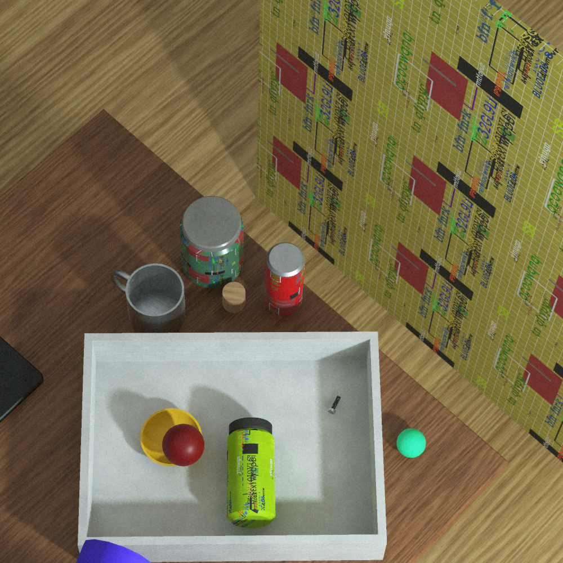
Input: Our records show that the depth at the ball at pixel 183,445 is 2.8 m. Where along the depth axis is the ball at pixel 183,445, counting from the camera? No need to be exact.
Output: 2.8 m.
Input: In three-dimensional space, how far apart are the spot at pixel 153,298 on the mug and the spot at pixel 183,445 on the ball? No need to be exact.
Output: Approx. 0.3 m.
